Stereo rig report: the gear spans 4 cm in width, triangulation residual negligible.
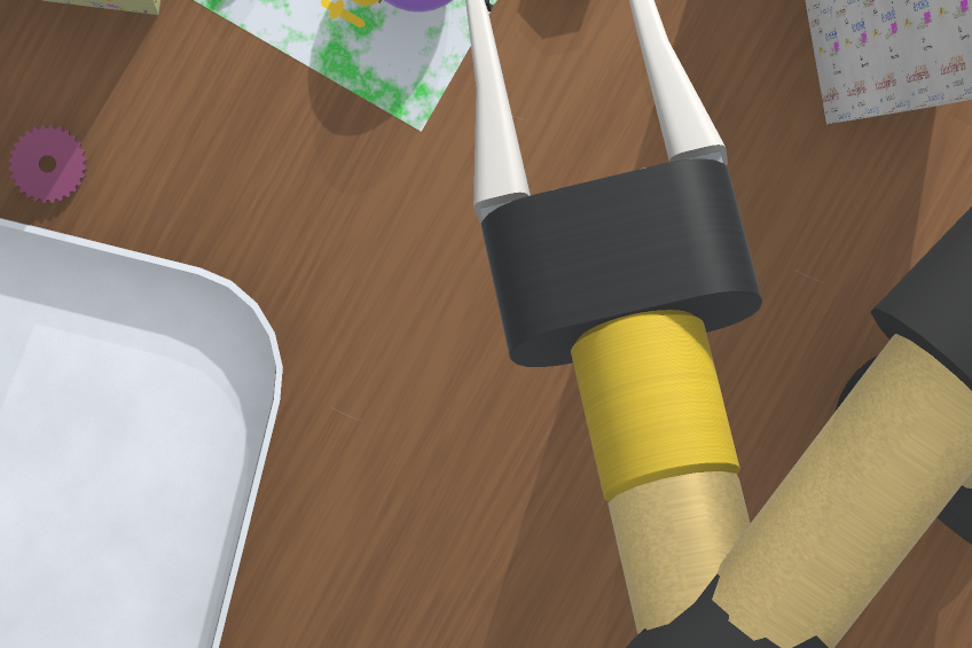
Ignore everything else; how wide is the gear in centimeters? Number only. 4
